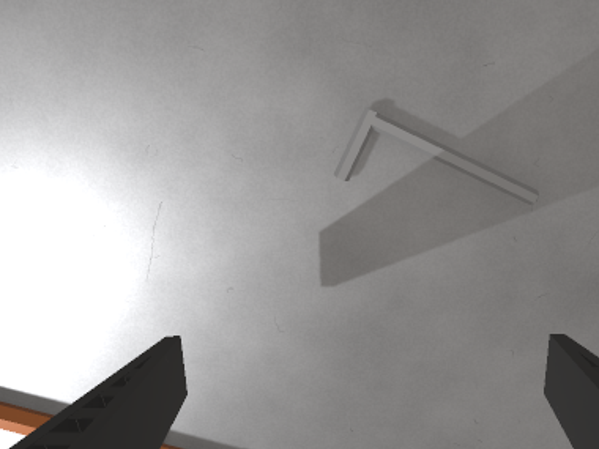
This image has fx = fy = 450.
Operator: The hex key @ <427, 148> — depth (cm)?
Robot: 12.2 cm
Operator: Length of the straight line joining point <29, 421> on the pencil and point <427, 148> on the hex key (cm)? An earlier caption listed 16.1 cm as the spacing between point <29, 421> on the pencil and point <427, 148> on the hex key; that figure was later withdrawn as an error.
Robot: 15.6 cm
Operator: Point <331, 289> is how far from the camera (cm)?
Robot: 14.3 cm
